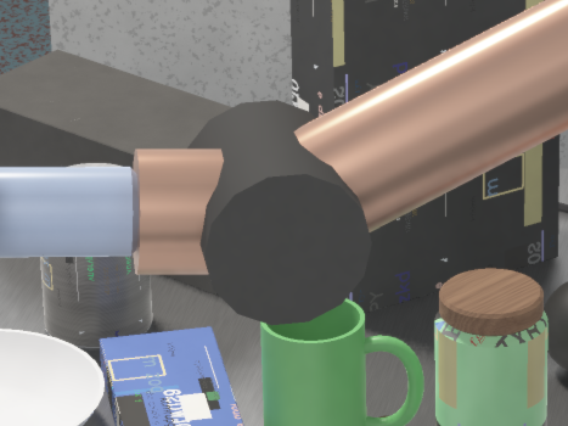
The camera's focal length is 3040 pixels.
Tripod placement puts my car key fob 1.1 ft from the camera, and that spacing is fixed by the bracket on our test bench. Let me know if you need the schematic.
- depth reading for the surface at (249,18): 8.6 ft
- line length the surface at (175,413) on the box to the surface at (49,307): 0.6 ft
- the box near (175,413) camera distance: 6.4 ft
